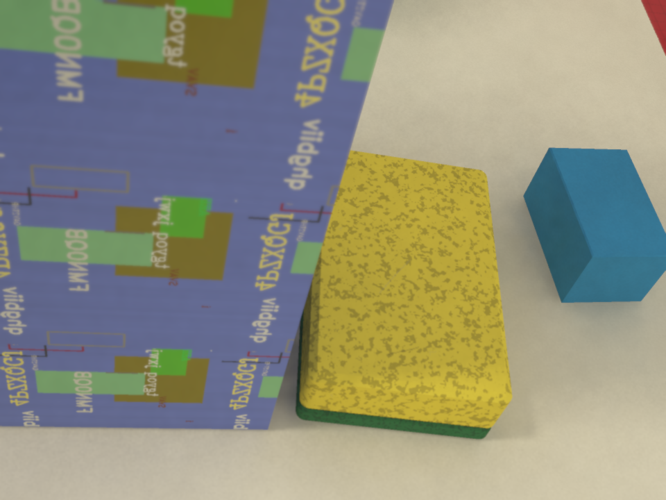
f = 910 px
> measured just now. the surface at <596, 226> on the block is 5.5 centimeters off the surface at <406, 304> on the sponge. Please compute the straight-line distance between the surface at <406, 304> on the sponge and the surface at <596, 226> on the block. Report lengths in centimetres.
5.5
